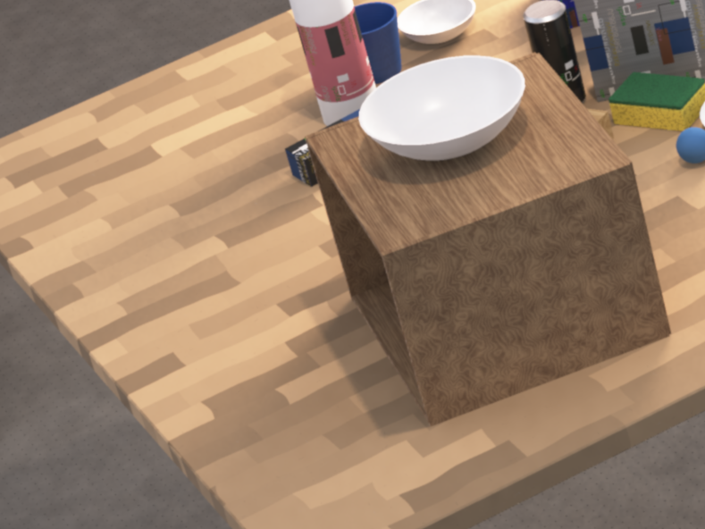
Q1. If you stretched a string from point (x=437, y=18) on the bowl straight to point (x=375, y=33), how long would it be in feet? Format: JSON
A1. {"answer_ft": 0.6}

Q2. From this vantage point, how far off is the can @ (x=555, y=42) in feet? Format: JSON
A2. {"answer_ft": 13}

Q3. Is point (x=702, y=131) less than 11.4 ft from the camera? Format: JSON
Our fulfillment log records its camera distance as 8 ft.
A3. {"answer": true}

